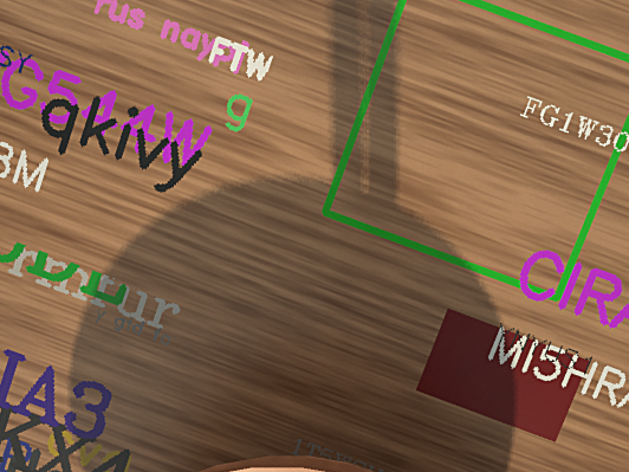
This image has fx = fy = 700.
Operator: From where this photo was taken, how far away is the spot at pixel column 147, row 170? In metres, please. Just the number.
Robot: 0.198
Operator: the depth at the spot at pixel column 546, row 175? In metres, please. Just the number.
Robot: 0.189
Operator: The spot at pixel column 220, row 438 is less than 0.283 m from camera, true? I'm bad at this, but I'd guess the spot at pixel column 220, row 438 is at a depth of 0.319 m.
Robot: yes
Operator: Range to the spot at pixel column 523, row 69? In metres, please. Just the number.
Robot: 0.187
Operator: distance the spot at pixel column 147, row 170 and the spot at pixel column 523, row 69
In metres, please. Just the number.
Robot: 0.108
